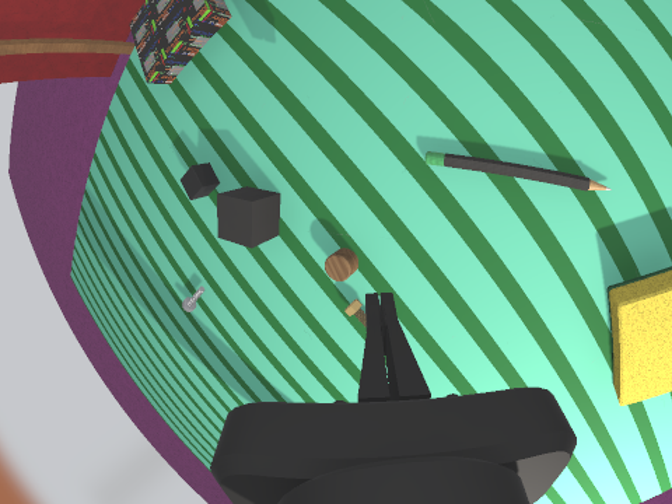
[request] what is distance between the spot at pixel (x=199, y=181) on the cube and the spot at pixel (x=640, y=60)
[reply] 414 mm
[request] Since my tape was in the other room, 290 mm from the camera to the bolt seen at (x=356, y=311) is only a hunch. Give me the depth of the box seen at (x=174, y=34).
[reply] 280 mm
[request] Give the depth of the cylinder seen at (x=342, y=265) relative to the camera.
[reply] 292 mm
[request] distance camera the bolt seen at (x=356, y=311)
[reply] 312 mm
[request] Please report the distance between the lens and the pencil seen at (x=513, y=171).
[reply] 217 mm
